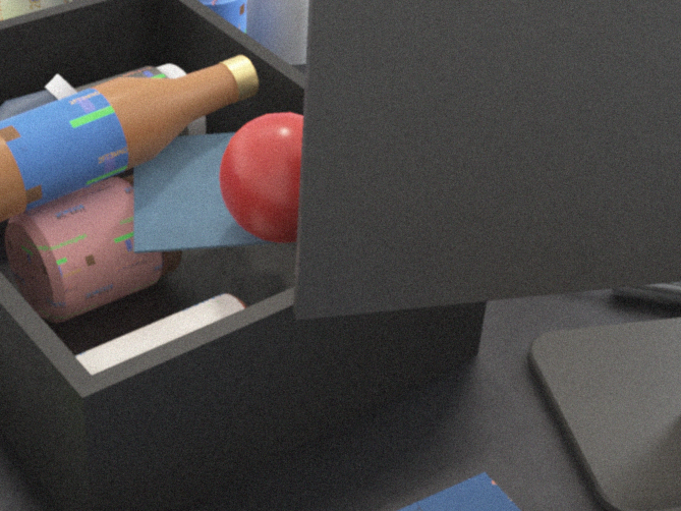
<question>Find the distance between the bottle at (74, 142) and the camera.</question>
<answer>836 mm</answer>
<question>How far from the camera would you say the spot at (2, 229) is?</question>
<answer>976 mm</answer>
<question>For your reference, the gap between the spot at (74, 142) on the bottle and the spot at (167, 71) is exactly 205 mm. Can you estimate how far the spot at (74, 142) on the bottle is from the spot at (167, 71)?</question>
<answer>205 mm</answer>
